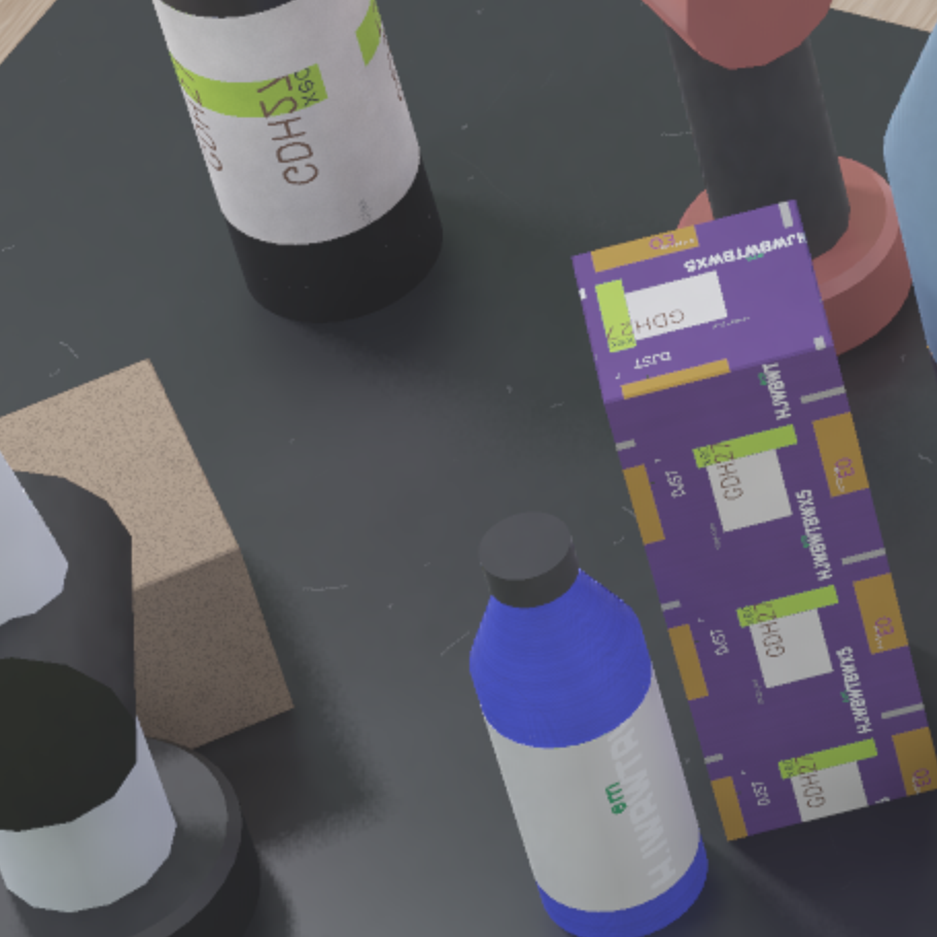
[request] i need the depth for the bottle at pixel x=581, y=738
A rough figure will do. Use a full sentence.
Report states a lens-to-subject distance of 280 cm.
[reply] Relative to the camera, the bottle at pixel x=581, y=738 sits at a depth of 280 cm.
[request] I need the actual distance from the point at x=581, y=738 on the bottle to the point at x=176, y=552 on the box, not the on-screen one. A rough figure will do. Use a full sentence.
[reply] The 3D distance between the point at x=581, y=738 on the bottle and the point at x=176, y=552 on the box comes to 25 cm.
